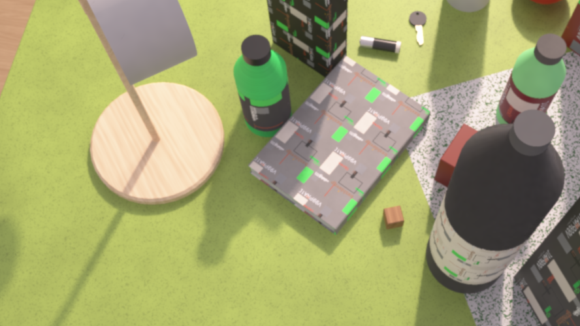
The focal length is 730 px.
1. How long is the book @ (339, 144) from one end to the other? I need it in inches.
7.4
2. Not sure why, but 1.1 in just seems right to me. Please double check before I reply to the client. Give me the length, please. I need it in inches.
7.4
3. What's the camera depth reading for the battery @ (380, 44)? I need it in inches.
35.7
